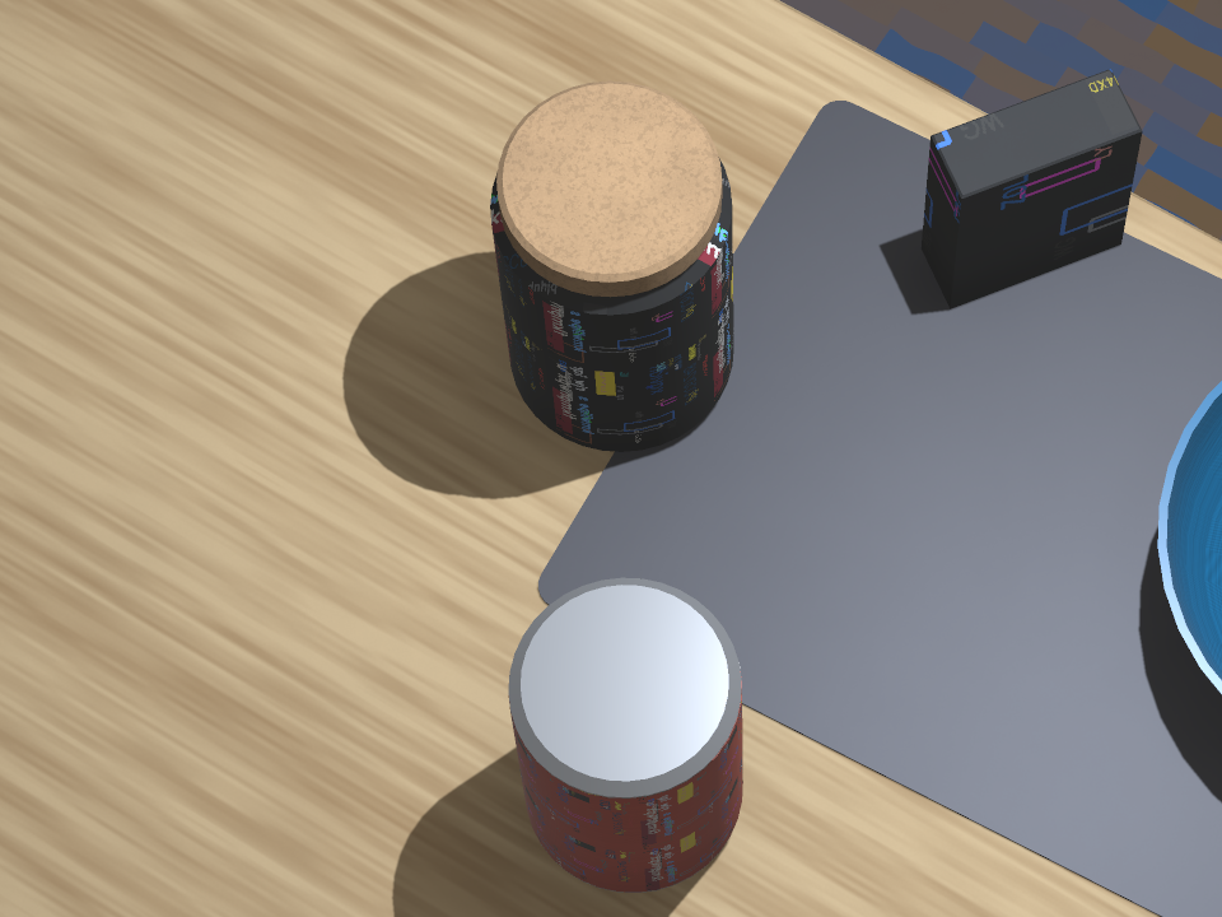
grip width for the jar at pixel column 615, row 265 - 0.08 m.
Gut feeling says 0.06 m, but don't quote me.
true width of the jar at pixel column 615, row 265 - 0.08 m.
